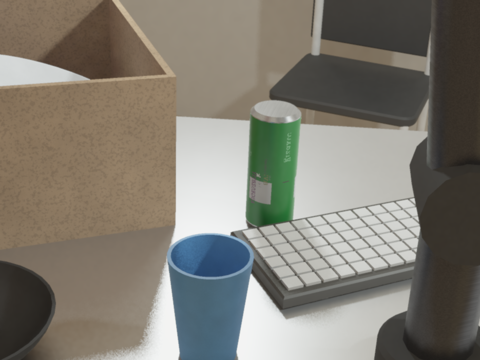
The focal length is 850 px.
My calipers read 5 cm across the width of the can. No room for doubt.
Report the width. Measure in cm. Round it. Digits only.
5
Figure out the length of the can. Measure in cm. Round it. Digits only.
13
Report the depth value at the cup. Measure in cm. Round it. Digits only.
66
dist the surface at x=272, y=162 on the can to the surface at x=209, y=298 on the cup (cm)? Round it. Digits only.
24
